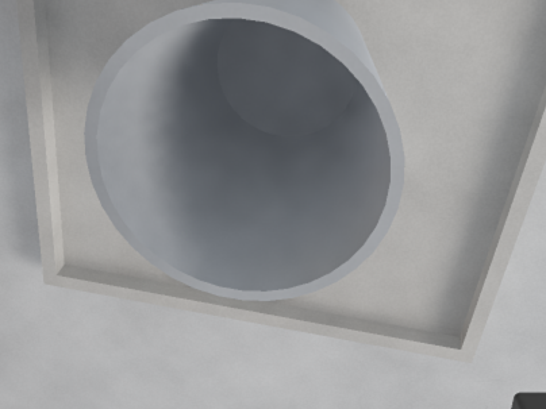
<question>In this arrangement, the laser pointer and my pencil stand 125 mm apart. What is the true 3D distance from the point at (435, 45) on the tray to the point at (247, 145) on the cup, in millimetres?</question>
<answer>67</answer>
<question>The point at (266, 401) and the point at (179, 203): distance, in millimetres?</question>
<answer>148</answer>
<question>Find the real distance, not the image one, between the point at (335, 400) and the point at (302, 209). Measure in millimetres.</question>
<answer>133</answer>
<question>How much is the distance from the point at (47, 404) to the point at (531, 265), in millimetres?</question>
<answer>232</answer>
